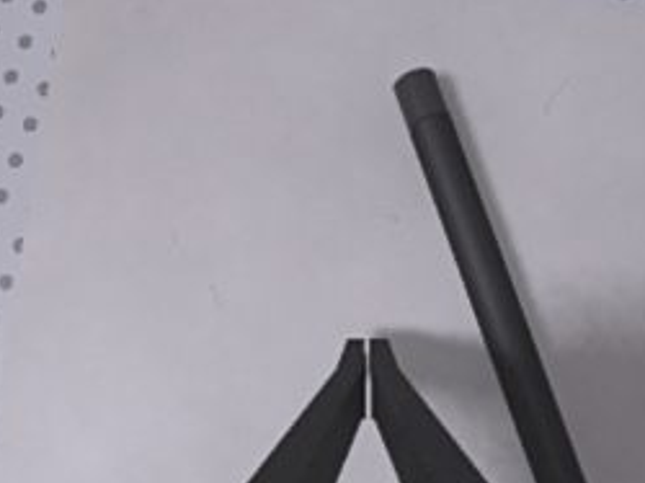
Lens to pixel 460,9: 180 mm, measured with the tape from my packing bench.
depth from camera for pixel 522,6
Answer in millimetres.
178 mm
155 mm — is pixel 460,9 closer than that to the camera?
no
